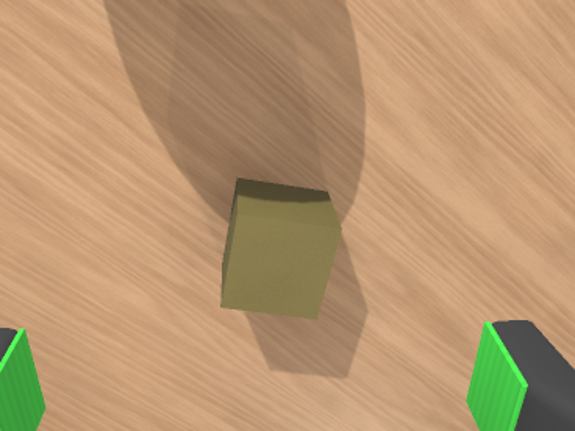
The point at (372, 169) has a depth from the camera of 16.2 cm.
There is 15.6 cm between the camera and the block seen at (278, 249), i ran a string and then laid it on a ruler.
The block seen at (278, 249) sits 15.6 cm from the camera.
